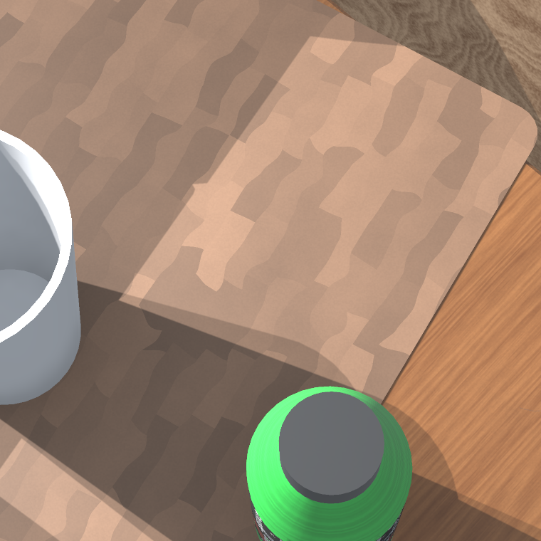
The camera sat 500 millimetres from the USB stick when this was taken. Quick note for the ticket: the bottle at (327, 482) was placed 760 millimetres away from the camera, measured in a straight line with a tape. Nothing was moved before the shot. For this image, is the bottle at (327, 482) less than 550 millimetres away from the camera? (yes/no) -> no
